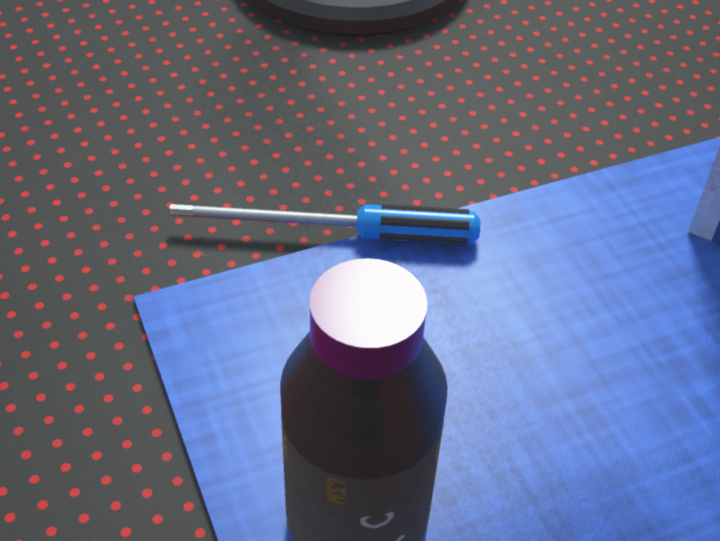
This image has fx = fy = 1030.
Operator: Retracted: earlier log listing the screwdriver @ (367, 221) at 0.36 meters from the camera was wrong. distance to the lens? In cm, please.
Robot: 43 centimetres
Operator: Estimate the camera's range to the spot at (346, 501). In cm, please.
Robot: 29 centimetres
